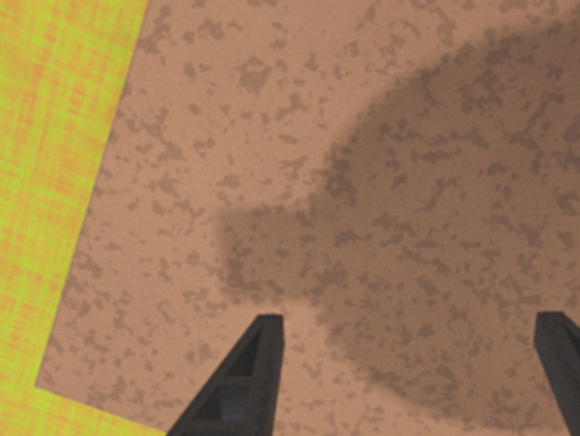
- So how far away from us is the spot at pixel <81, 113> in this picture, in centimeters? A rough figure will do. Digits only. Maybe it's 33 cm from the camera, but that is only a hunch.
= 17
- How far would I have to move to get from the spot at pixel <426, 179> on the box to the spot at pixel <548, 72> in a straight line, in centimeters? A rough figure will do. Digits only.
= 3
